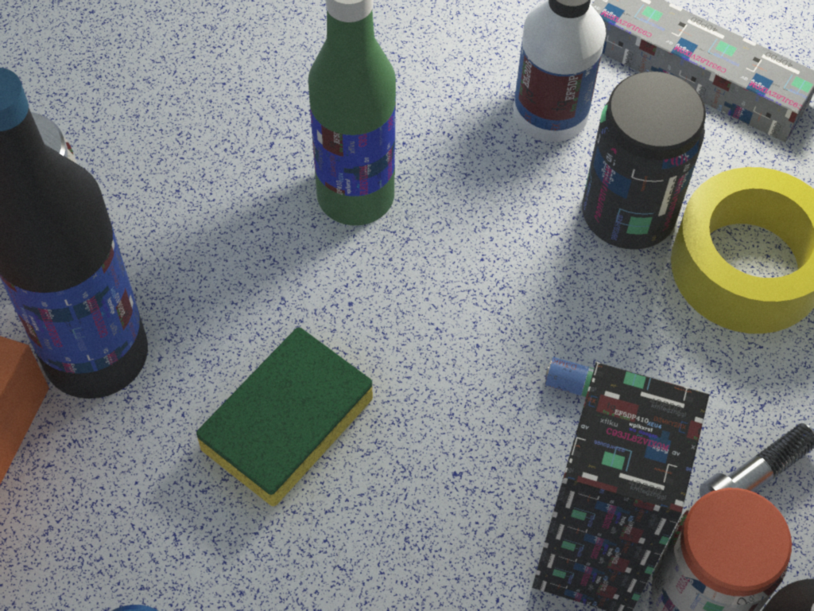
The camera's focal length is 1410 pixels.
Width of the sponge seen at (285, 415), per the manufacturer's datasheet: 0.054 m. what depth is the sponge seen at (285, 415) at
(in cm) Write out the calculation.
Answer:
True size ≈ 5.4 cm (as stated)
Edge pixels: (246, 379), (325, 450)
Apparent size = √((325 − 246)² + (450 − 379)²) = 106 px
Depth = focal length × true size ÷ apparent size = 1410 × 5.4 ÷ 106 = 71.8 cm
